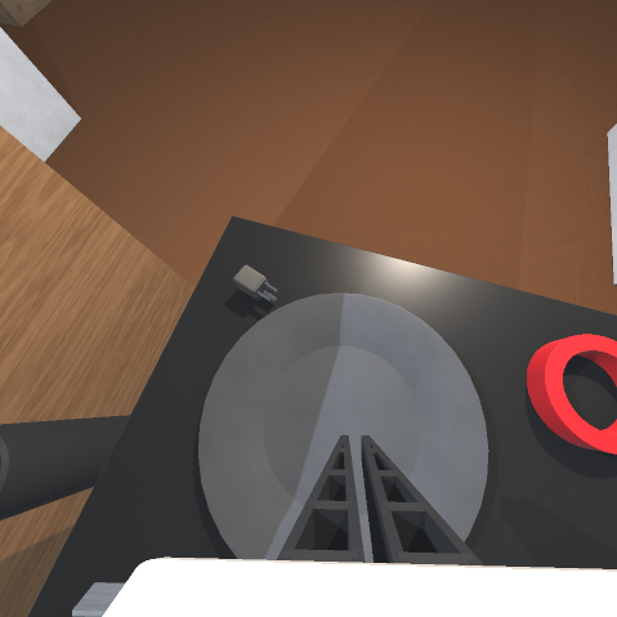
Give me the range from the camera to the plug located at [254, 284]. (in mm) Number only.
280

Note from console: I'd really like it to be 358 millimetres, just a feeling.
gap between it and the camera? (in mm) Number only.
280

